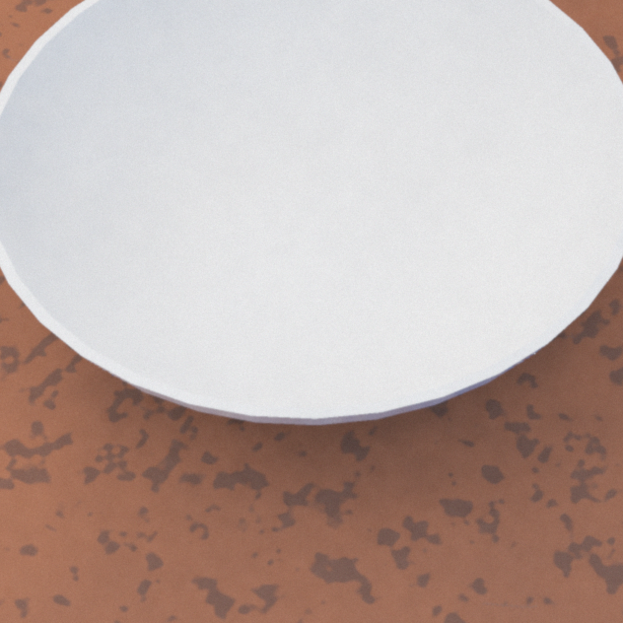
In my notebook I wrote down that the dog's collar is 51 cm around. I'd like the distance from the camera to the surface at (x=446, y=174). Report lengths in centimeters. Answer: 57.2
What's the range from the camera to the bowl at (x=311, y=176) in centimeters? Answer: 57.3
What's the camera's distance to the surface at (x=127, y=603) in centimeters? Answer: 48.8
